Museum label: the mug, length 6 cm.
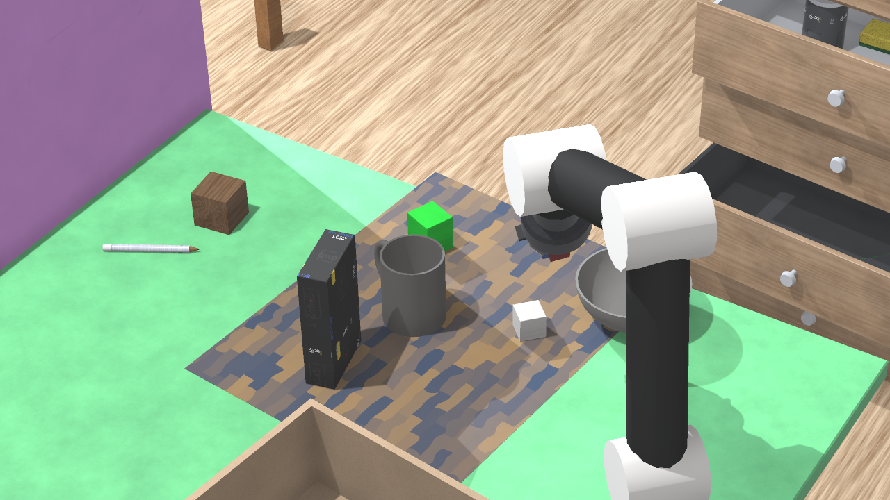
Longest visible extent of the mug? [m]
0.06
